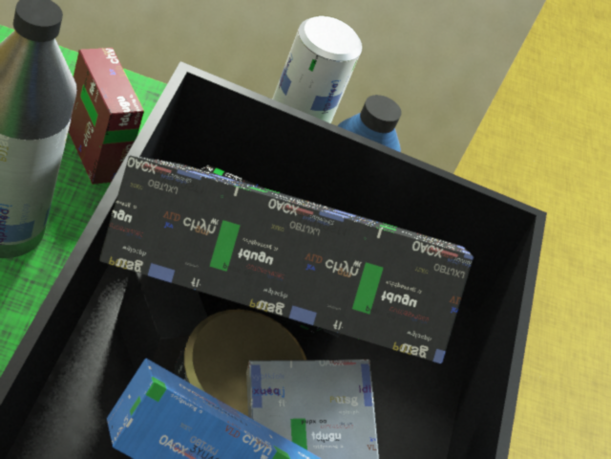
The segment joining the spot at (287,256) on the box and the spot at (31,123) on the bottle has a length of 217 mm.
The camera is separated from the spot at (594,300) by 2108 mm.
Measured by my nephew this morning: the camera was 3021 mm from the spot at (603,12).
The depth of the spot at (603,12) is 3021 mm.
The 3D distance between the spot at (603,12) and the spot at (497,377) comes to 2233 mm.
